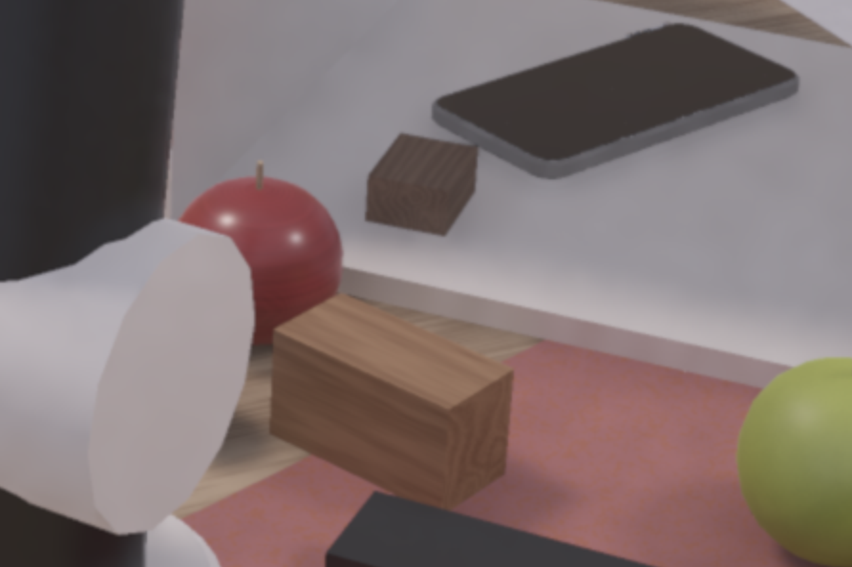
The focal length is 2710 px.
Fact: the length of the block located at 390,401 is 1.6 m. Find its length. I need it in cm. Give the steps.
1.6 m can't be right, so I'll go by the picture.
Depth ≈ 88.4 cm
Edge pixels: (274, 352), (505, 454)
Span in pixels = √((505 − 274)² + (454 − 352)²) = 253 px
Real span = depth × span in pixels / focal length = 88.4 × 253 / 2710 = 8.3 cm
